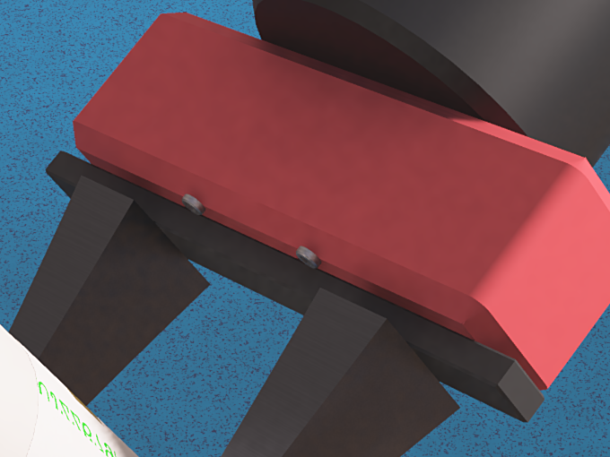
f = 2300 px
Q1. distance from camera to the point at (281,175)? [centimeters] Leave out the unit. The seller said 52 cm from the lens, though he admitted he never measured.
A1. 42.9

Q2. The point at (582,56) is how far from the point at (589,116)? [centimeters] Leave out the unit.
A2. 1.3

